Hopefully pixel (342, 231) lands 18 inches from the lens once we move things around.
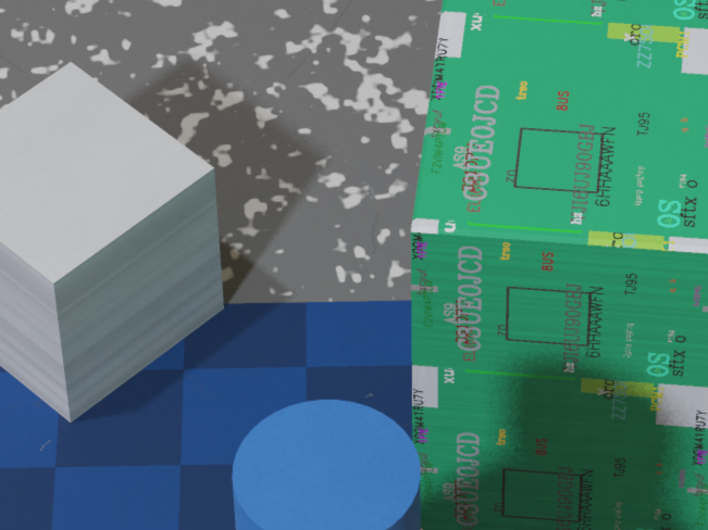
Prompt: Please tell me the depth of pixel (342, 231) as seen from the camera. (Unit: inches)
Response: 33.8

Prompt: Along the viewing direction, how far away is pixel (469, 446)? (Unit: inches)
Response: 27.2

